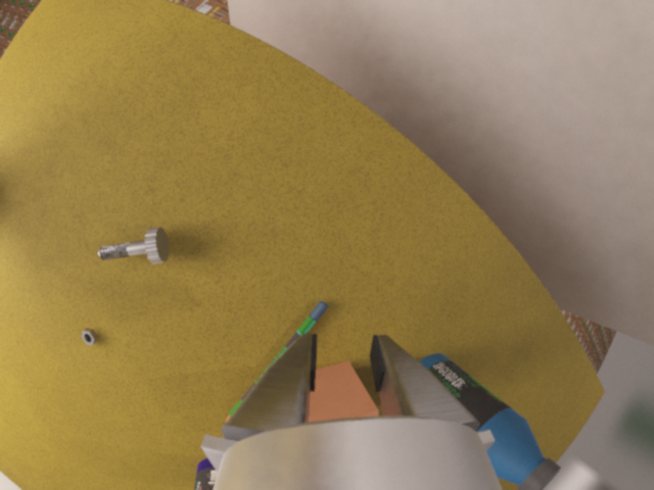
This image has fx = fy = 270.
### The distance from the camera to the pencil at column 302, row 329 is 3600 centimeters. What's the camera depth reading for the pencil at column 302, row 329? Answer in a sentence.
Roughly 18.8 centimeters. The 3600 centimeters figure must have the wrong number or unit.

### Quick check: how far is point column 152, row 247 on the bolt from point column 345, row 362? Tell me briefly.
Approximately 17.1 centimeters.

